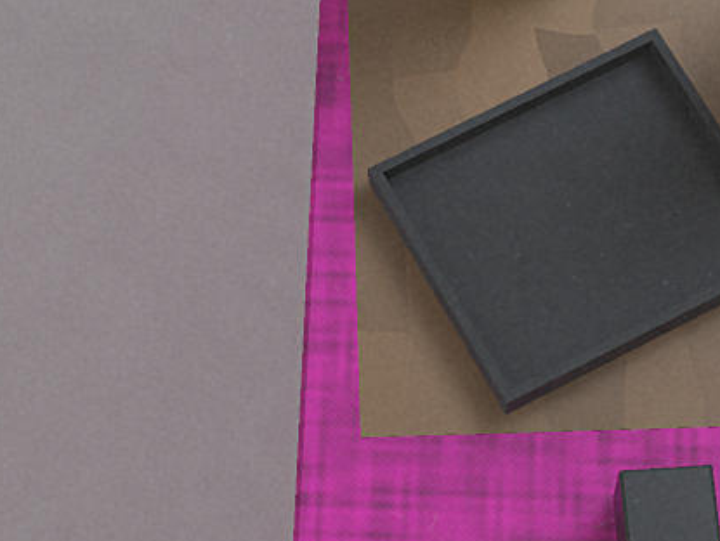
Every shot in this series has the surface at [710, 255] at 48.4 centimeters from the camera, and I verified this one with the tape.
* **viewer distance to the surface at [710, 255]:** 48.4 centimeters
